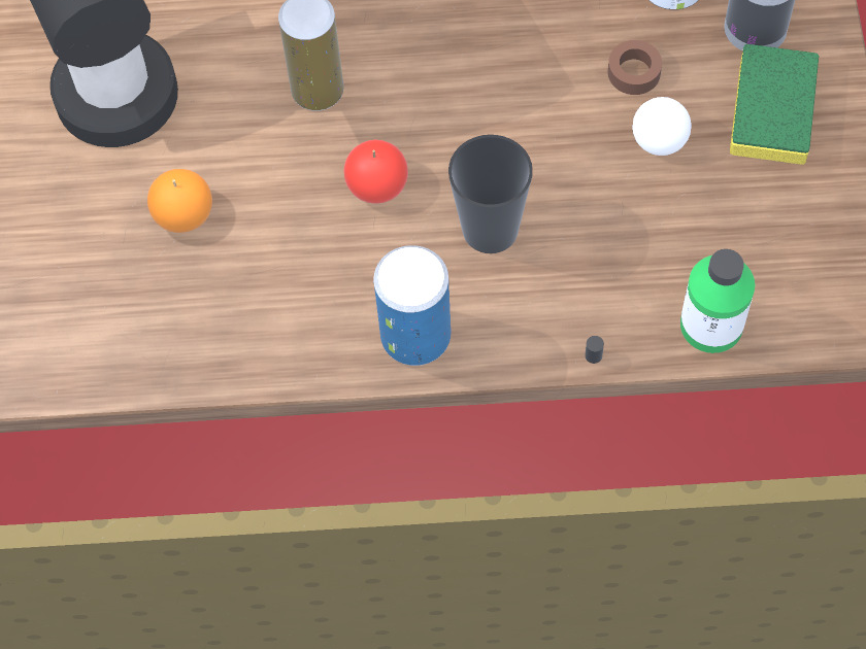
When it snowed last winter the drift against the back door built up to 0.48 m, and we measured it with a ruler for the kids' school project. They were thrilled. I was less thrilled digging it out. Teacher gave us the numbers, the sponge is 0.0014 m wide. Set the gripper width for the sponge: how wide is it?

That 0.0014 m doesn't fit this picture. I'd estimate 0.07 m.

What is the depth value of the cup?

~1.77 m

